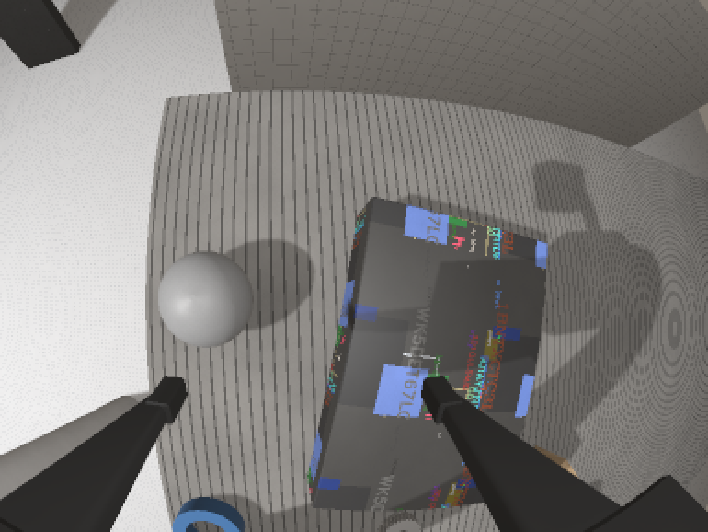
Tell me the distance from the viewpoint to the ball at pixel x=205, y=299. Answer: 15 centimeters
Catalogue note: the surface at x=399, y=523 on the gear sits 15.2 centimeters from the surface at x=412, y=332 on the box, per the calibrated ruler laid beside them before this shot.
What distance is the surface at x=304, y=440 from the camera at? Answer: 19.2 centimeters
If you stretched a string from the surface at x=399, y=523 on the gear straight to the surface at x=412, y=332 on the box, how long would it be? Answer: 15.2 centimeters
